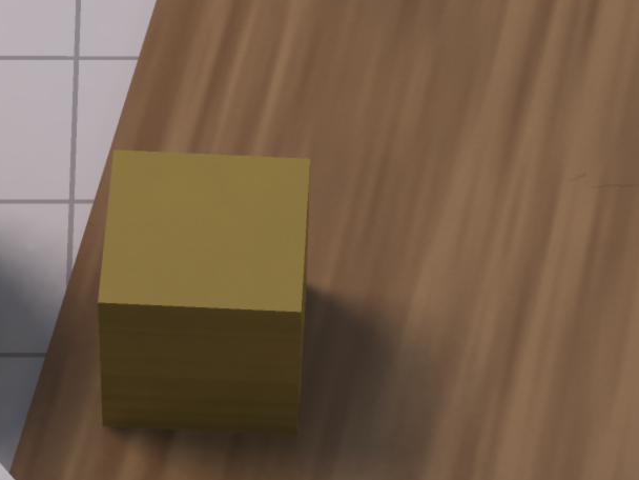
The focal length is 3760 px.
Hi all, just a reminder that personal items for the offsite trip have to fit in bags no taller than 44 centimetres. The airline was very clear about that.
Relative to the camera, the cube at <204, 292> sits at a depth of 63.2 centimetres.
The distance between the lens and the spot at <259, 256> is 63.7 centimetres.
